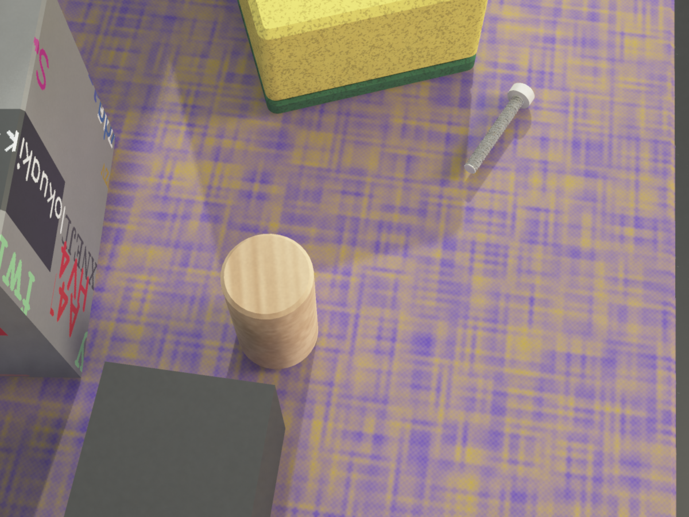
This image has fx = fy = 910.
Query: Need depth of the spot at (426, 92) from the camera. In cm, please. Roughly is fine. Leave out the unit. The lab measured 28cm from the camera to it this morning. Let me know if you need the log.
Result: 28
